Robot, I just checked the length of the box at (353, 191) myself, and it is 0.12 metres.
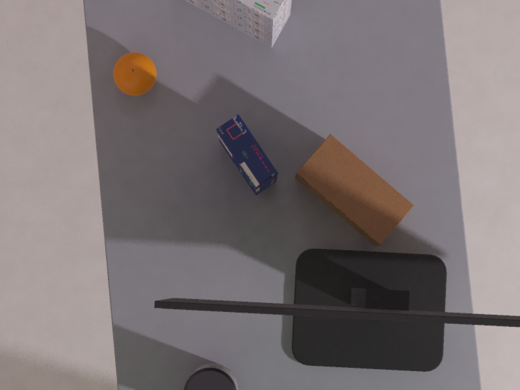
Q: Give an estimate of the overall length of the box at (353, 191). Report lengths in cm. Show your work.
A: Real size: about 12.0 cm, as given
There's nothing to calculate: the length is 12.0 cm.
